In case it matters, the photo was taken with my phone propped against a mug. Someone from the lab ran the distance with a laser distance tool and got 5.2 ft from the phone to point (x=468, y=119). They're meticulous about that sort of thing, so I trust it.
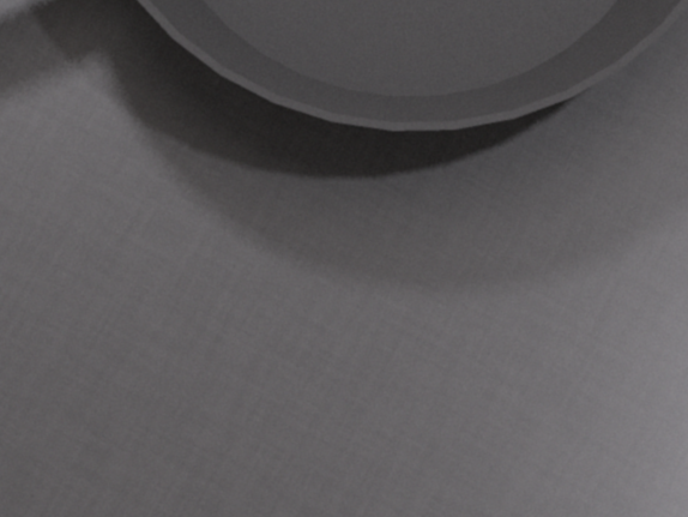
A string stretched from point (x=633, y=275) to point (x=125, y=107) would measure 0.7 ft.
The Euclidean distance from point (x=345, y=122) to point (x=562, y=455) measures 0.5 ft.
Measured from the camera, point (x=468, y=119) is 5.2 ft away.
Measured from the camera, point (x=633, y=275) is 5.3 ft away.
